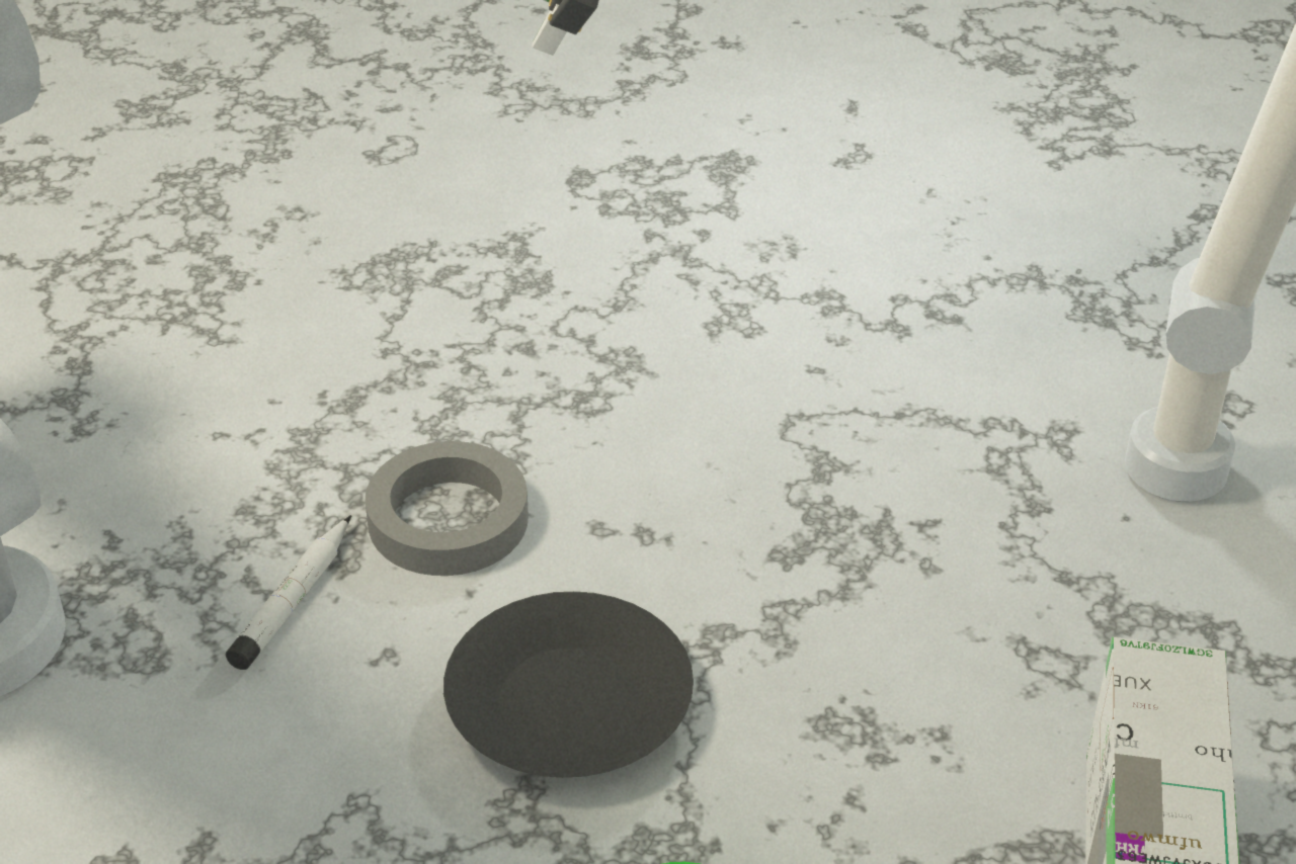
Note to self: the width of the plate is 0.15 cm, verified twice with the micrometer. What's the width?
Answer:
Roughly 0.15 m. The 0.15 cm figure must have the wrong number or unit.
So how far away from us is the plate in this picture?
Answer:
It's about 1.27 m away.
